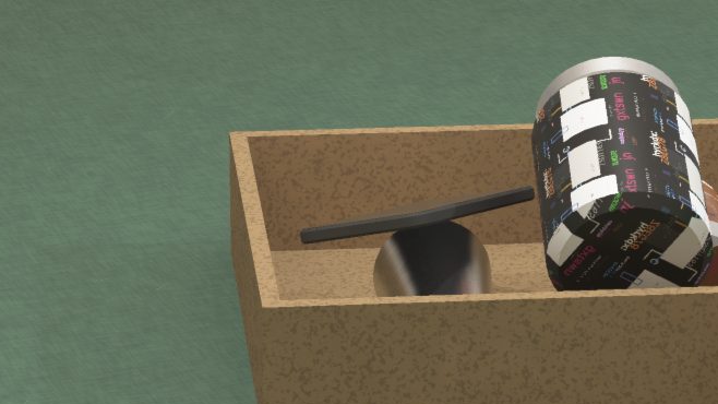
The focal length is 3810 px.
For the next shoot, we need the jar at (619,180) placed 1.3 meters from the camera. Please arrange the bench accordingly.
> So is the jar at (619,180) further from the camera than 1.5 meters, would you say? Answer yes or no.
yes
